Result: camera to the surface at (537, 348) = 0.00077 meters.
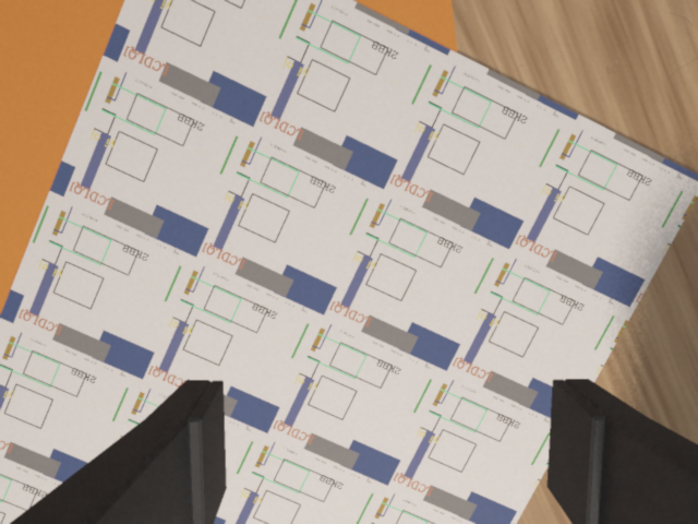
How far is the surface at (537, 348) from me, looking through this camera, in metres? About 0.214 meters, going by the photo. Is 0.00077 meters a typo?
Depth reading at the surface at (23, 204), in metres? Around 0.203 meters.
